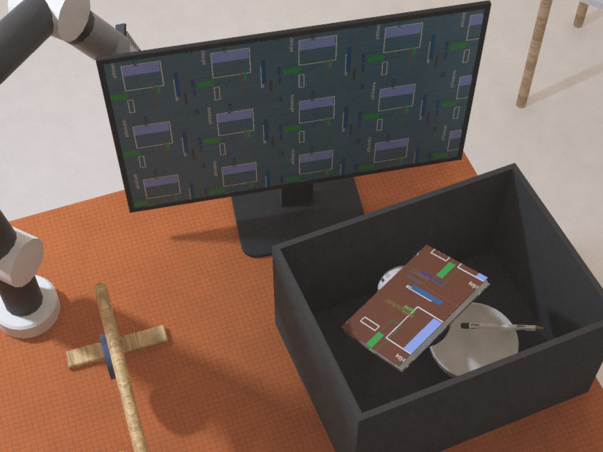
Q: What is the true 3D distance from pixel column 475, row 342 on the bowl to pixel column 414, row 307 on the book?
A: 0.23 m
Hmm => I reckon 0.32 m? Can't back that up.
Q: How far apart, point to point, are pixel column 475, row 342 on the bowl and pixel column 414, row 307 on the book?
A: 0.23 m
